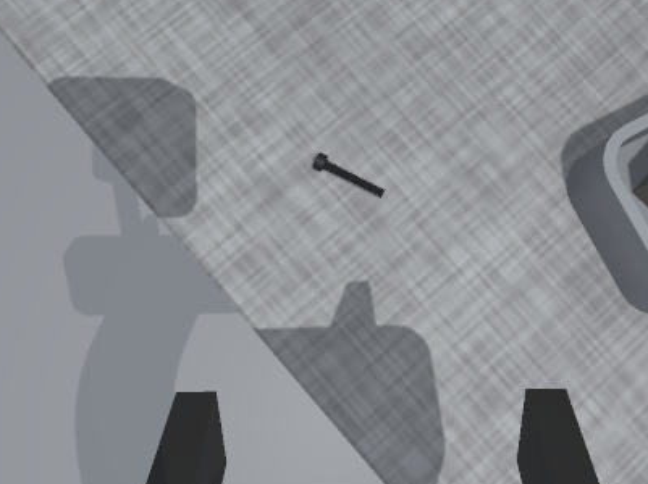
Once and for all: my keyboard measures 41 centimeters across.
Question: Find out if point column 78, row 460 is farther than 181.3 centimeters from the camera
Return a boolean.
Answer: false

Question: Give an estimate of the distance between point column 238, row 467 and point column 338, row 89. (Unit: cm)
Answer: Roughly 94.9 centimeters in a straight line.

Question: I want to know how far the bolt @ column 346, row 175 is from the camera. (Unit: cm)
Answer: Approximately 31.6 centimeters.

